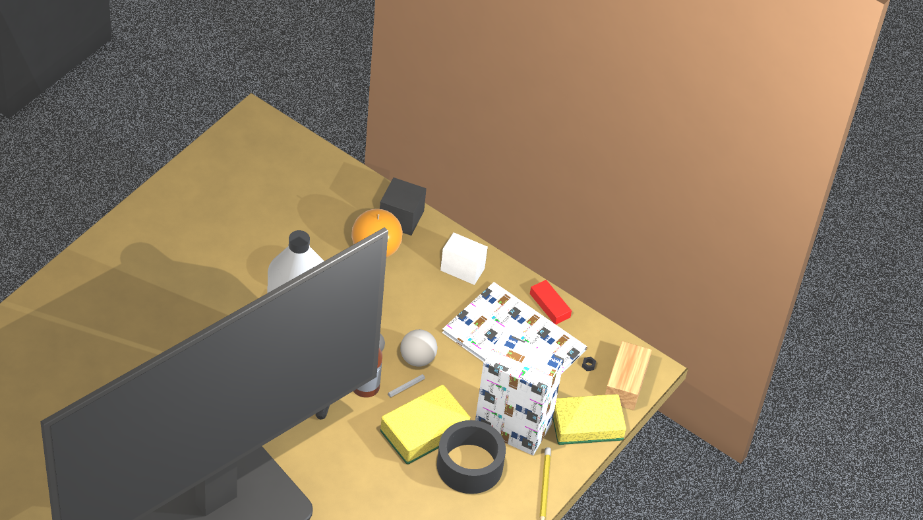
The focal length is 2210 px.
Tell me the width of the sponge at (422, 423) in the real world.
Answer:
The sponge at (422, 423): about 0.08 m.
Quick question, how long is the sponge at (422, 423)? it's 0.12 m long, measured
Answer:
0.12 m, as you mentioned.
